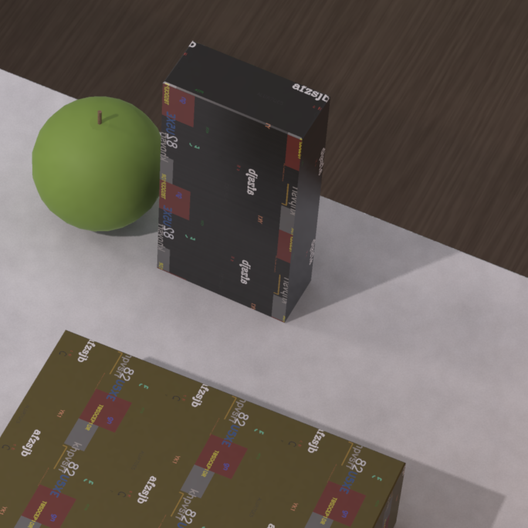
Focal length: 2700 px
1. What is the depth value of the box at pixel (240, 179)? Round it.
It's 154cm away.
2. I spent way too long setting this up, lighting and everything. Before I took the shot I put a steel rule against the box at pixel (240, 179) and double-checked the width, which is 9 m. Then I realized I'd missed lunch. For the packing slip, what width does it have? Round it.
Roughly 9cm. The 9 m figure must have the wrong number or unit.
